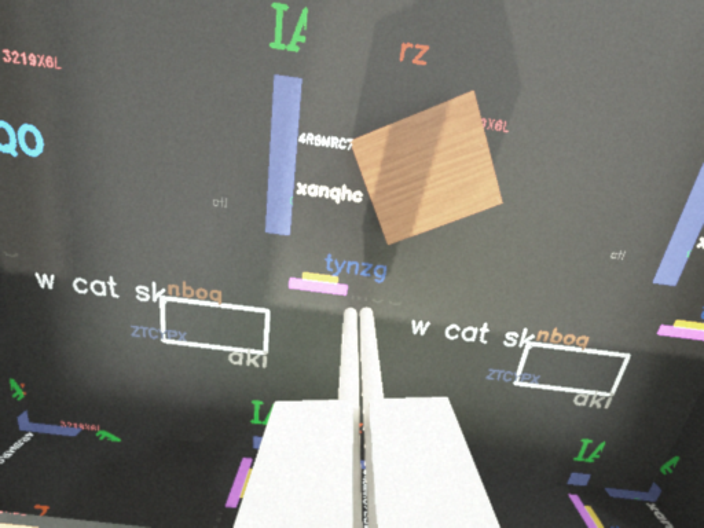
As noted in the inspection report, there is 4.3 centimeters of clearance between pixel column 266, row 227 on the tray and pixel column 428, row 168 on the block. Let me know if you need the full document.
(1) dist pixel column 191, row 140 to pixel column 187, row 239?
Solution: It comes to 2.5 centimeters.
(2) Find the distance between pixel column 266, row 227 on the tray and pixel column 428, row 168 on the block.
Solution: It's 4.3 centimeters.
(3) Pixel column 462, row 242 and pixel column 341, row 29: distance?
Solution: It comes to 5.7 centimeters.
